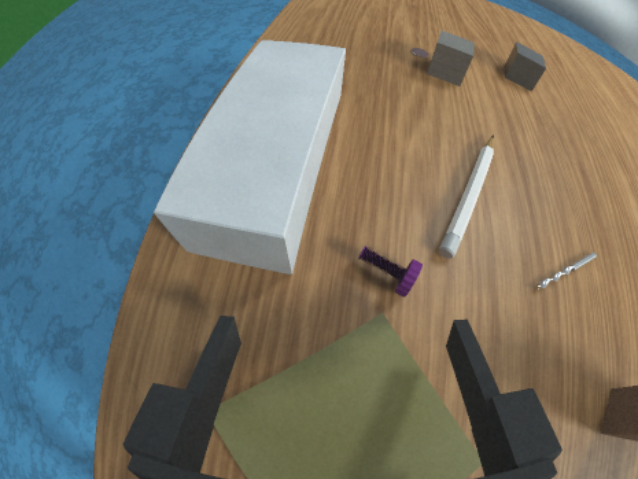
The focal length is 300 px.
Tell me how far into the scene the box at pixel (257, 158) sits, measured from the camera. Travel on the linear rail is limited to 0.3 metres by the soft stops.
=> It's roughly 0.133 metres from the lens.
